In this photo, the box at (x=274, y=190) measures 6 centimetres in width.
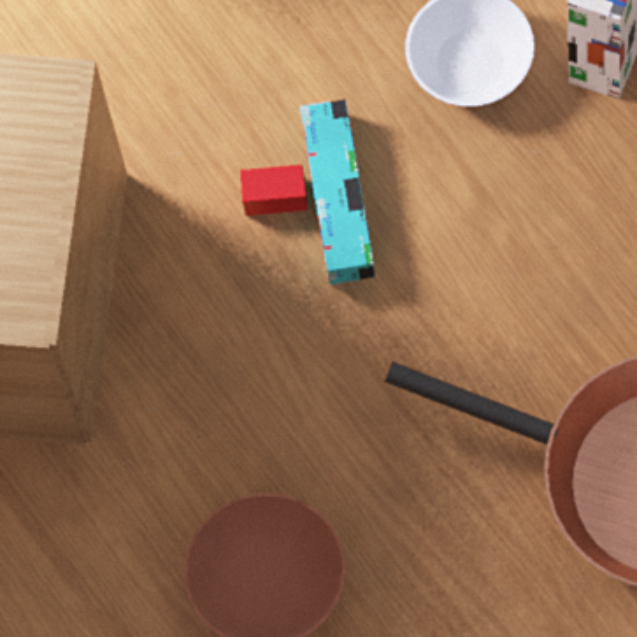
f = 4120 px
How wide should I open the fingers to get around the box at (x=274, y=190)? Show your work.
Actual span: about 6.0 cm (given)
There's nothing to calculate: the width is 6.0 cm.
